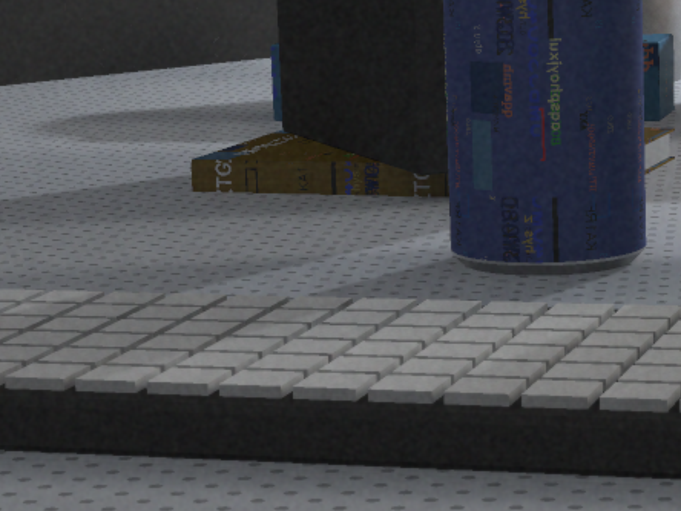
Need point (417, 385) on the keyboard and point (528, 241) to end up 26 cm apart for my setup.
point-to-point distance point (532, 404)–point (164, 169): 55 cm
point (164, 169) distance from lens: 115 cm
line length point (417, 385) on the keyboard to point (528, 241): 23 cm
